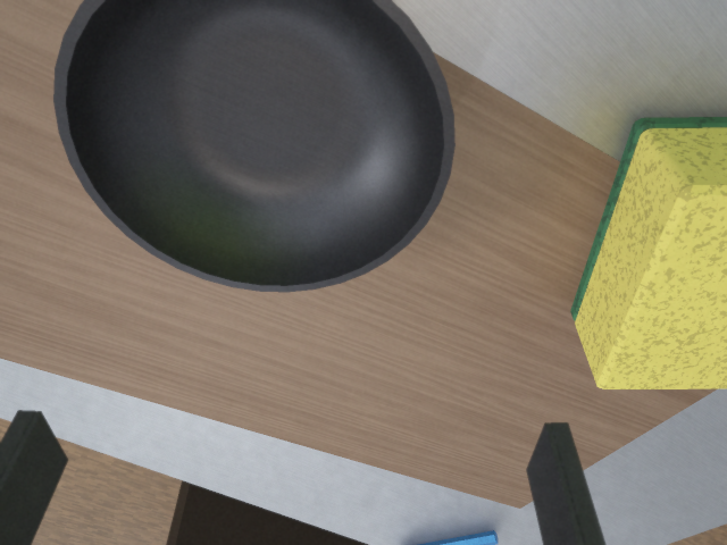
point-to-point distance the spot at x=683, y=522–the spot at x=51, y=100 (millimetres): 436
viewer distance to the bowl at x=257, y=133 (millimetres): 185
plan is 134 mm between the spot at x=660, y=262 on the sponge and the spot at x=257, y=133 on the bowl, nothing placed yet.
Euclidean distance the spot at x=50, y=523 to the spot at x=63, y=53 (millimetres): 2350
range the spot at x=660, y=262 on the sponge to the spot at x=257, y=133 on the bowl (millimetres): 131
